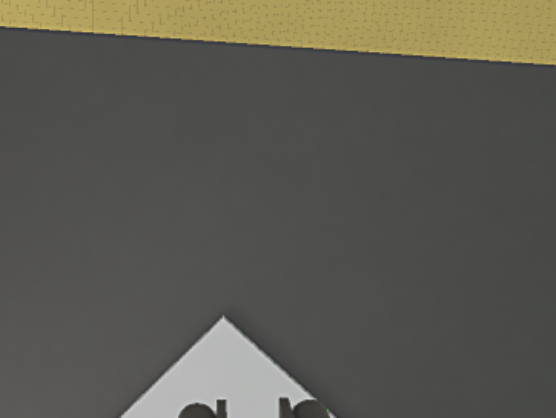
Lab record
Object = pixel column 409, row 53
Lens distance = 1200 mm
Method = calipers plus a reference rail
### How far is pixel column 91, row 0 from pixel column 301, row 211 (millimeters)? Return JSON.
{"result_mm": 1092}

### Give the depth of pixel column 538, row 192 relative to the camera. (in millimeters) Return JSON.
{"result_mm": 271}

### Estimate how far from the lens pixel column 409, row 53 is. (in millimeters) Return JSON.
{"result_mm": 1200}

